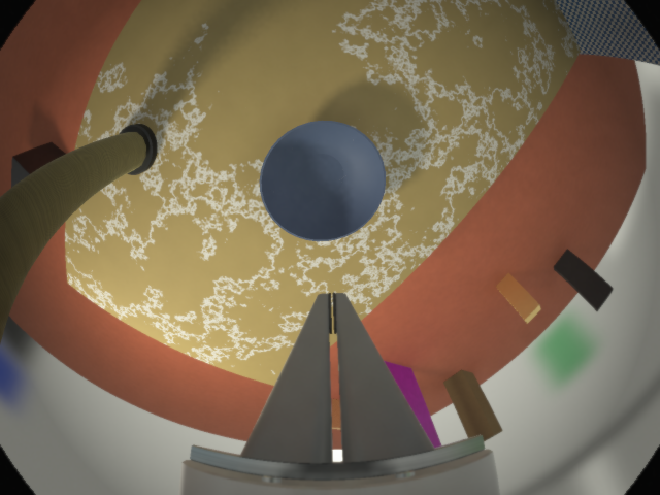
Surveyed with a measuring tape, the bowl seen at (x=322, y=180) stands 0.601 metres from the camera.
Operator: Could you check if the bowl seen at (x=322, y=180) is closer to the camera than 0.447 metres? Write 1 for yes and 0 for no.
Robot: 0
